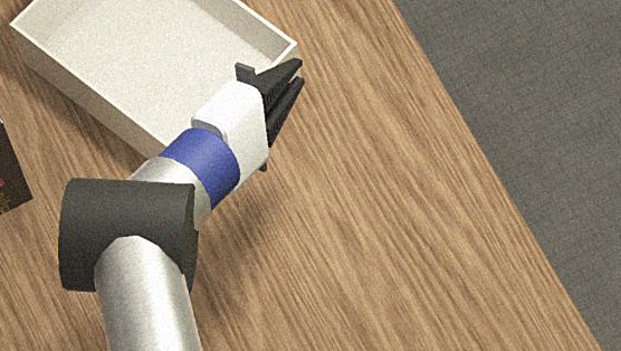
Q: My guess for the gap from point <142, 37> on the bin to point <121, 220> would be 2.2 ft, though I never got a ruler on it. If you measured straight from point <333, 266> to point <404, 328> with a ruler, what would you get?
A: 0.3 ft.
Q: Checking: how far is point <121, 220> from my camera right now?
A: 6.3 ft.
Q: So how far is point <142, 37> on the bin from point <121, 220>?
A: 1.7 ft.
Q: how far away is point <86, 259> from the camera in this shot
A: 6.3 ft.
